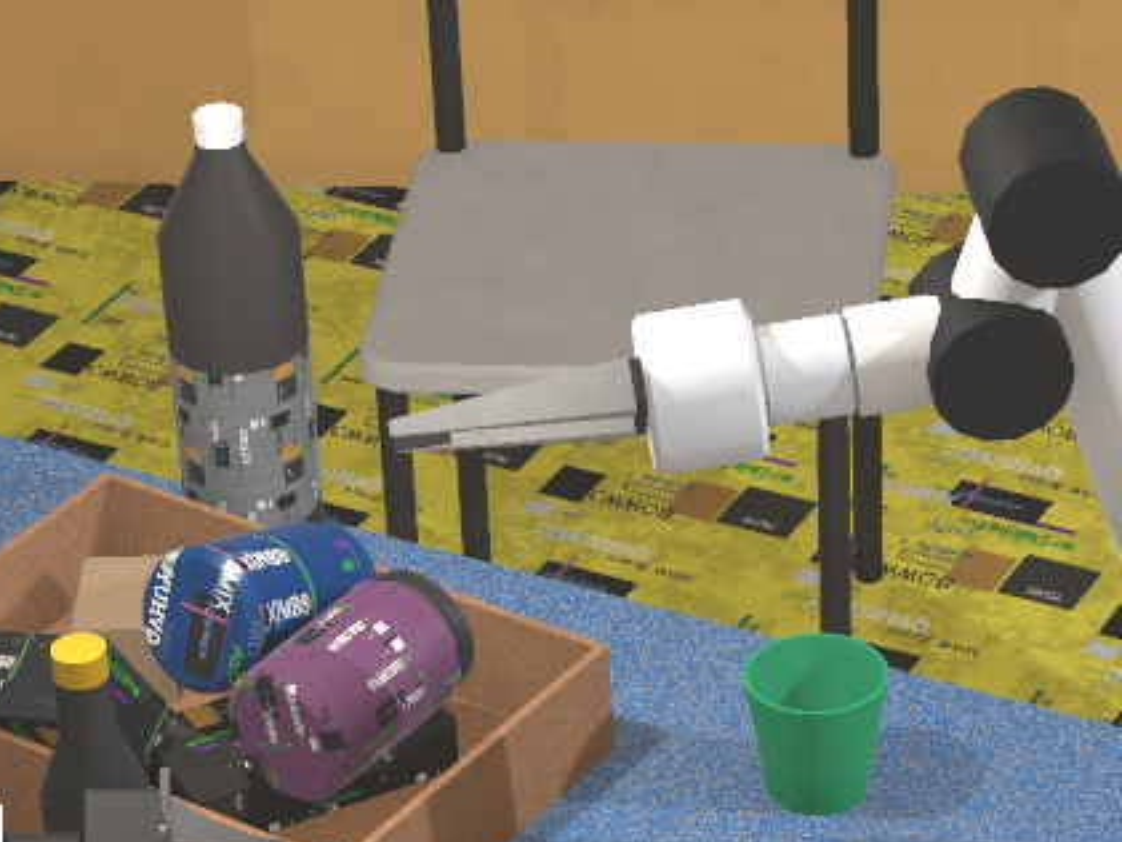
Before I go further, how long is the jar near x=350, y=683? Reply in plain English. About 0.15 m, I think.
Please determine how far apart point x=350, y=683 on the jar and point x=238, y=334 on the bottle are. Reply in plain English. Roughly 0.3 m in a straight line.
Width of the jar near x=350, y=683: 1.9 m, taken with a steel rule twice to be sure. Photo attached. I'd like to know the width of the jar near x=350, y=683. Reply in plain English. About 0.08 m, going by the photo. Is 1.9 m a typo?
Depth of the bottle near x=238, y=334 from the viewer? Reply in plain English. That's 2.96 m.
